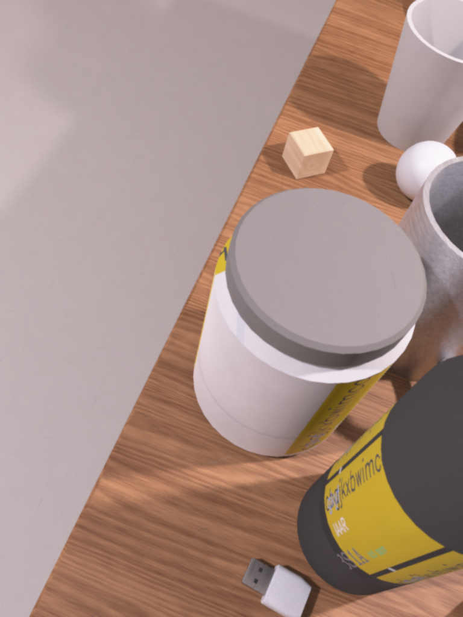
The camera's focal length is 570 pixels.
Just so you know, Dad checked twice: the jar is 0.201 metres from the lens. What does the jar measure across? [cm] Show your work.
Distance ≈ 20.1 cm (your figure)
Opposite edges: (214, 274), (385, 372)
Span in pixels = sqrt((385 - 214)^2 + (372 - 274)^2) = 197 px
True span = distance * span in pixels / focal length = 20.1 * 197 / 570 = 6.9 cm
